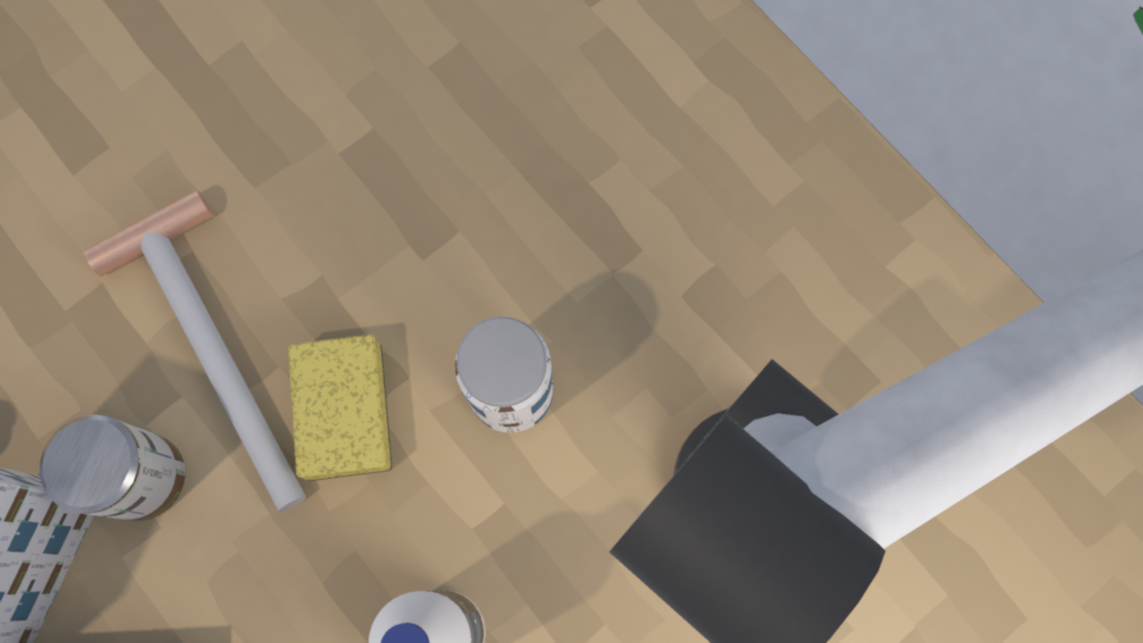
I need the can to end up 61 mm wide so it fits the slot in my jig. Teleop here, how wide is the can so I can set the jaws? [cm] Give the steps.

Depth ≈ 80.6 cm
Edge pixels: (105, 516), (119, 421)
Apparent span = √((119 - 105)² + (516 - 421)²) = 96 px
Focal length ≈ 1070 px
Physical span = depth × apparent span / focal length = 80.6 × 96 / 1070 = 7.2 cm
